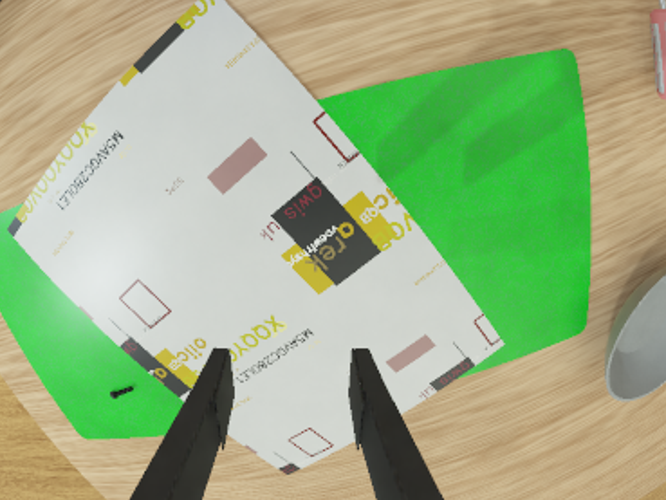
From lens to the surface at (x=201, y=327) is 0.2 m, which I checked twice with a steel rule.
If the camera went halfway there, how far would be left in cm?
10 cm
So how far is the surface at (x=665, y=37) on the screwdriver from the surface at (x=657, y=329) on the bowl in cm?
19.8 cm
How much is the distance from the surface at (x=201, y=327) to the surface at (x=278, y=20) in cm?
15.2 cm
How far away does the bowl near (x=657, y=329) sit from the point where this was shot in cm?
22.9 cm
